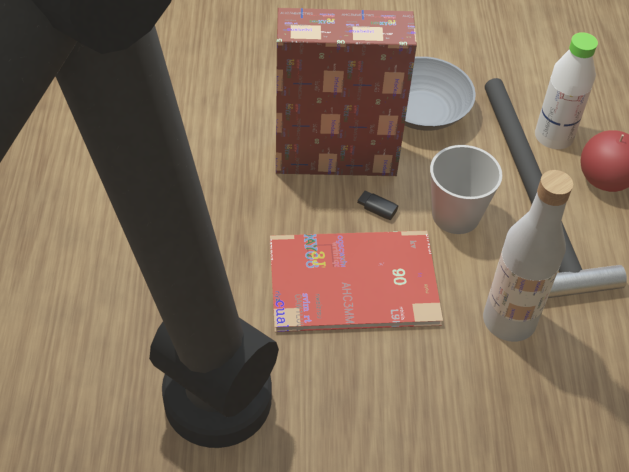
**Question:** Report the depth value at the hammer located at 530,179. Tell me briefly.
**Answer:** About 122 cm.

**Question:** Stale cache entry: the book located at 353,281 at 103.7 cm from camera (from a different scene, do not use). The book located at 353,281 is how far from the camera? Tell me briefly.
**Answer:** Around 113.3 cm.

